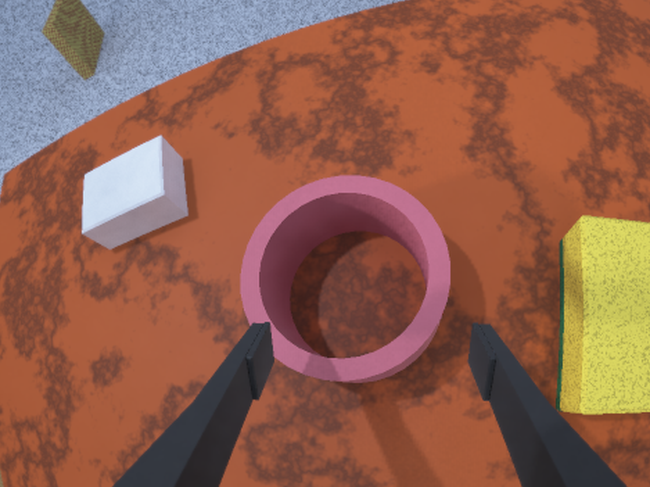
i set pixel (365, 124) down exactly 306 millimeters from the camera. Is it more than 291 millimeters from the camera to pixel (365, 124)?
Yes
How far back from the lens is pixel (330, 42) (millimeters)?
Depth: 348 millimeters.
